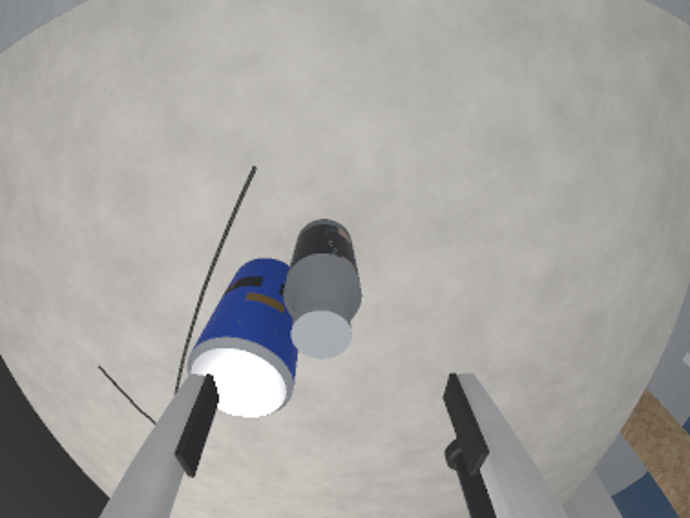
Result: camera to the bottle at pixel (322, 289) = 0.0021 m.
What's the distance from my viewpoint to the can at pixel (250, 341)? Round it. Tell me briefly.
0.17 m from the camera.

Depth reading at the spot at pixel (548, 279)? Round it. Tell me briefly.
0.3 m.

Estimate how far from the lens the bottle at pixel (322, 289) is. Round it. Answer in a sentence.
Roughly 0.17 m. The 0.0021 m figure must have the wrong number or unit.

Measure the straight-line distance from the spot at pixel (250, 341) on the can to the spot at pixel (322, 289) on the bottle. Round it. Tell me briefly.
Looks like 0.05 m.

